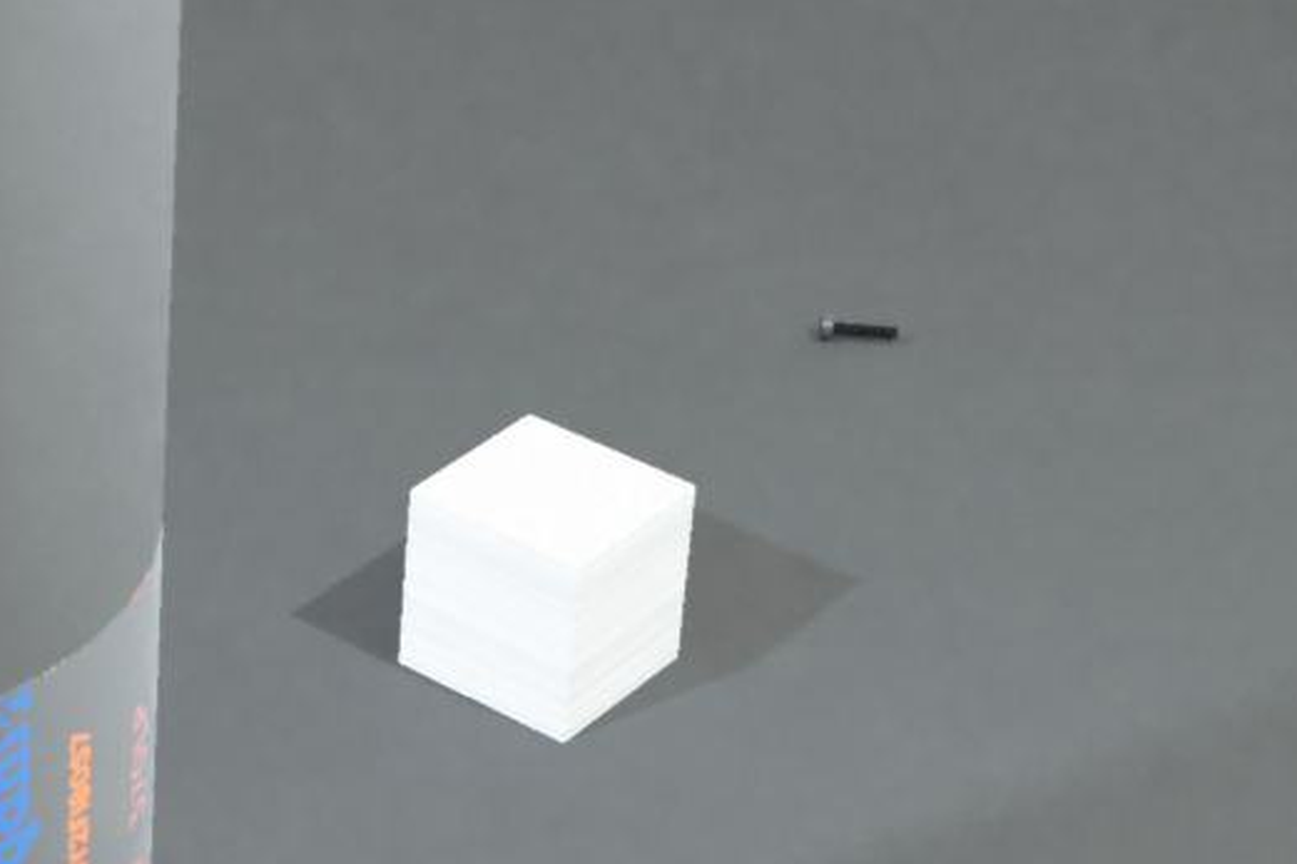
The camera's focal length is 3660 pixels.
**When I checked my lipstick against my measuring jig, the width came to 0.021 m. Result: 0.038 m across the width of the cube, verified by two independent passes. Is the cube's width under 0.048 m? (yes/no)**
yes

